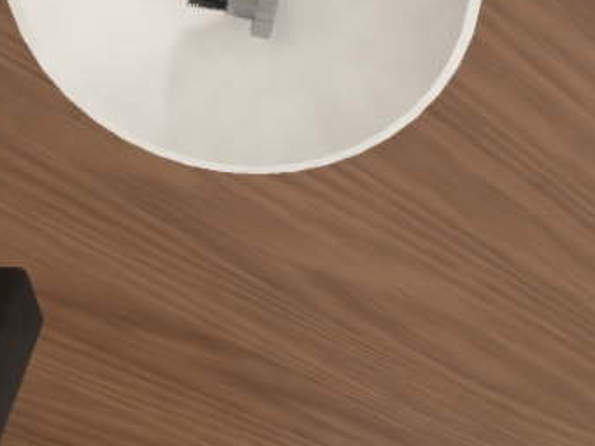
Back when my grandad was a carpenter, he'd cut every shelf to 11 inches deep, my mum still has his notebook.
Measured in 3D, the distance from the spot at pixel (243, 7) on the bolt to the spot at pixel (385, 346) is 7 inches.
